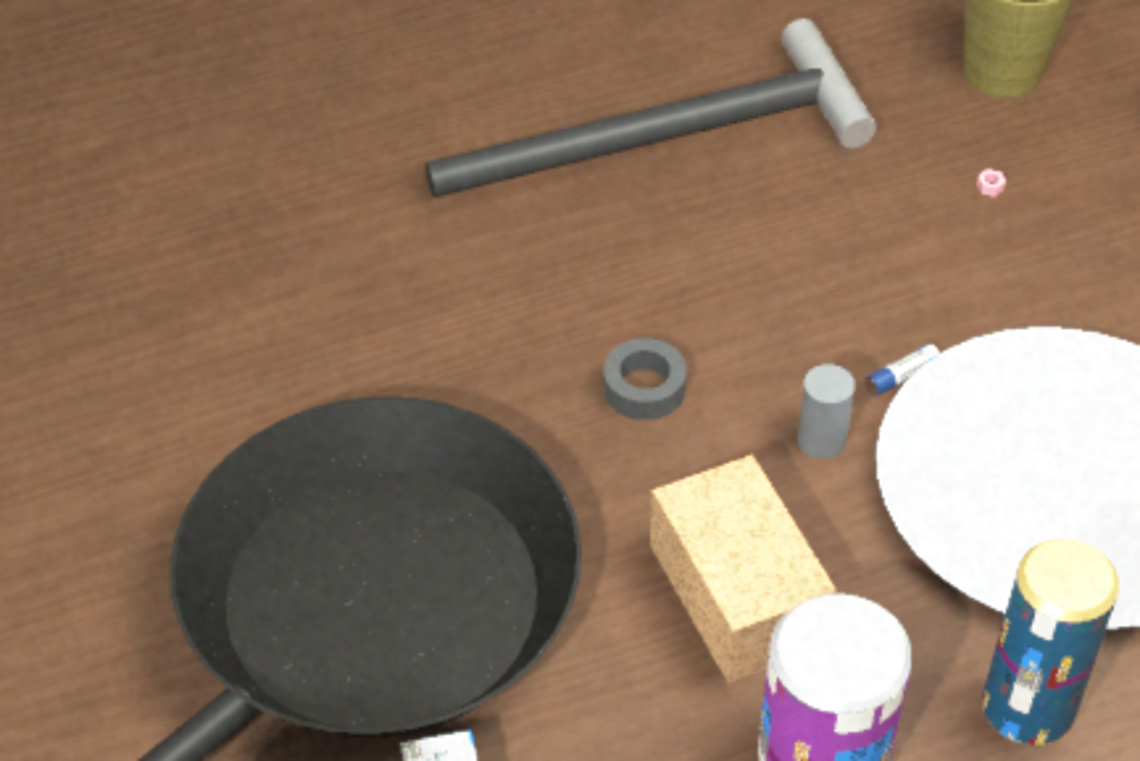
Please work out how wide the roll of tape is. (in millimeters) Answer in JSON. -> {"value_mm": 52}
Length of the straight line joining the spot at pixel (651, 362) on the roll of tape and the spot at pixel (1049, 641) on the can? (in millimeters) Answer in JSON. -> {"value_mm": 358}
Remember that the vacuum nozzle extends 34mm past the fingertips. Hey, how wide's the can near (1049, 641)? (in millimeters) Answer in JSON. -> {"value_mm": 52}
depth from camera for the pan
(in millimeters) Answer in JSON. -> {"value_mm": 1290}
